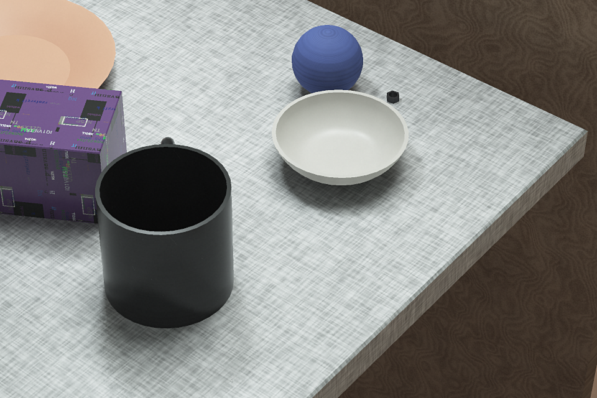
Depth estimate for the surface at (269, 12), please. Around 55.2in.
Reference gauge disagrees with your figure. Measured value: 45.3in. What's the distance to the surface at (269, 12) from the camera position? It's 45.3in away.
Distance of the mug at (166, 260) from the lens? 35.1in.
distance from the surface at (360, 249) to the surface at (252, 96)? It comes to 6.2in.
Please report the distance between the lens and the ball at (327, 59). The camera is 41.3in from the ball at (327, 59).
